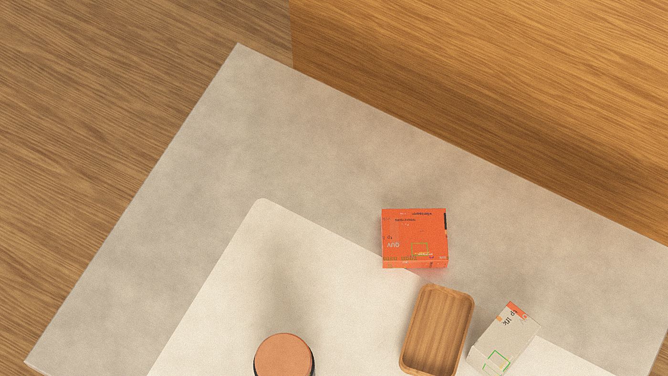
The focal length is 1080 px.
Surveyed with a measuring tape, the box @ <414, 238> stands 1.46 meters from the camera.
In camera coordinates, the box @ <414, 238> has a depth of 1.46 meters.
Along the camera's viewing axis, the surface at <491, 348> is 1.35 meters out.
